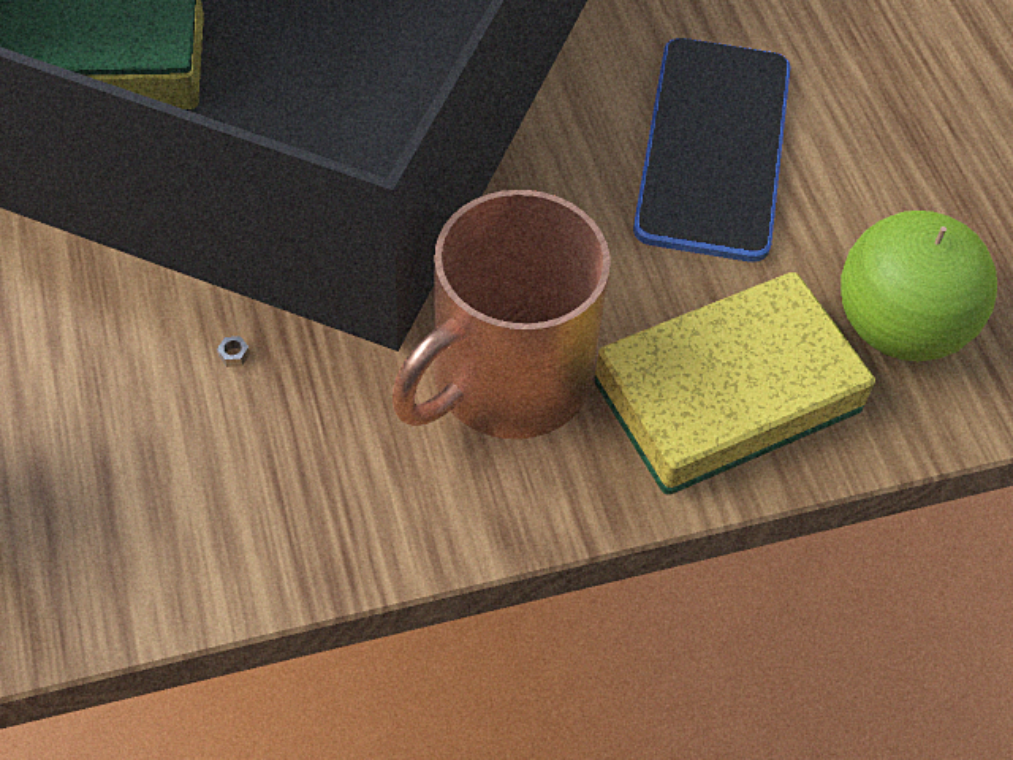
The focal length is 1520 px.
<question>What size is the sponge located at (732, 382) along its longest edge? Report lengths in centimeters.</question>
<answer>11.3 centimetres</answer>
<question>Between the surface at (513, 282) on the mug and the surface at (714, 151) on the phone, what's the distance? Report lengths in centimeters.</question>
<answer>14.9 centimetres</answer>
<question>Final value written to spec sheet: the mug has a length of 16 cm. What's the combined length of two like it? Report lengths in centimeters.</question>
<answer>32 centimetres</answer>
